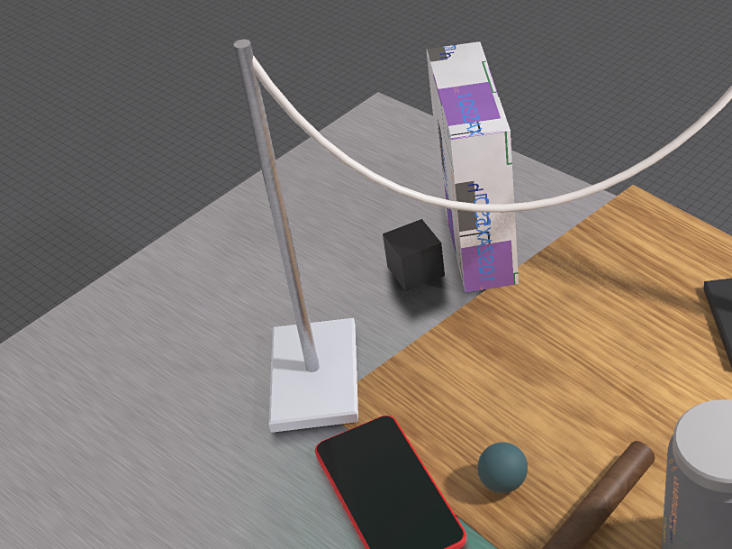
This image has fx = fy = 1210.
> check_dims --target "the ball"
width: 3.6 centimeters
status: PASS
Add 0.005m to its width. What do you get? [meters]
0.041
